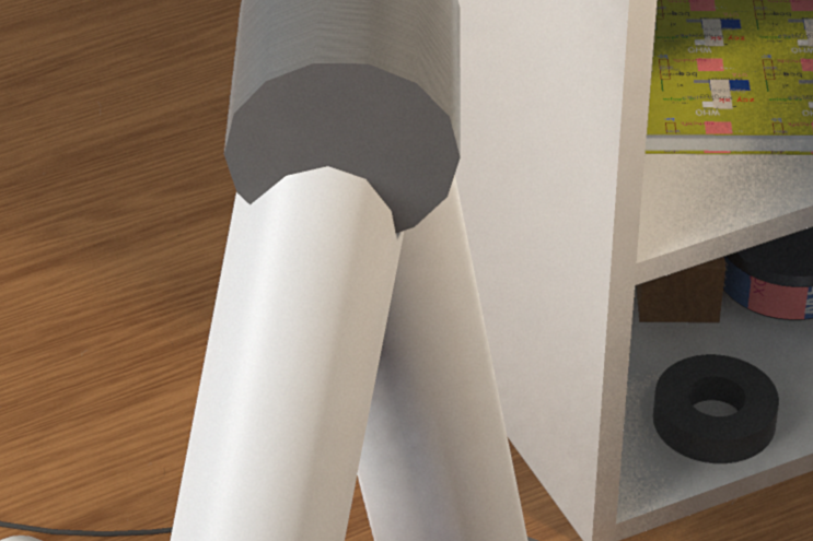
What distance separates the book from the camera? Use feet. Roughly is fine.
4ft
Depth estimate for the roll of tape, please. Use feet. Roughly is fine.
5ft
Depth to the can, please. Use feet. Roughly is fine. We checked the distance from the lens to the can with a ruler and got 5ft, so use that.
5ft
